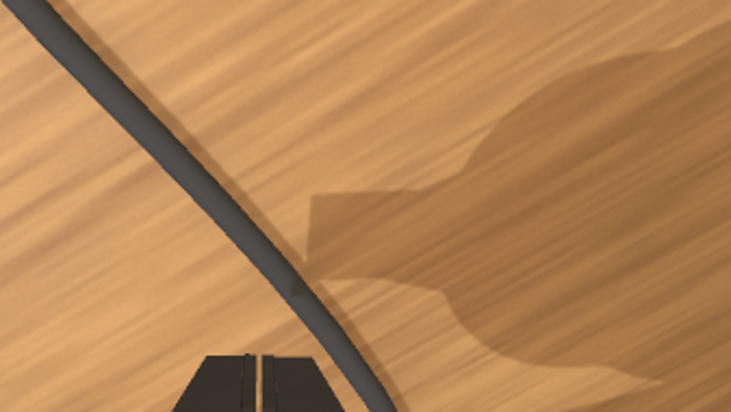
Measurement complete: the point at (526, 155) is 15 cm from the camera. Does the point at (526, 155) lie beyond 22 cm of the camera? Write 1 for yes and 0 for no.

0

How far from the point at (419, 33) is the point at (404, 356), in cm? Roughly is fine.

Between the point at (404, 356) and the point at (419, 33), the distance is 8 cm.

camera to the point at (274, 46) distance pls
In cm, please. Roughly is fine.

The point at (274, 46) sits 13 cm from the camera.

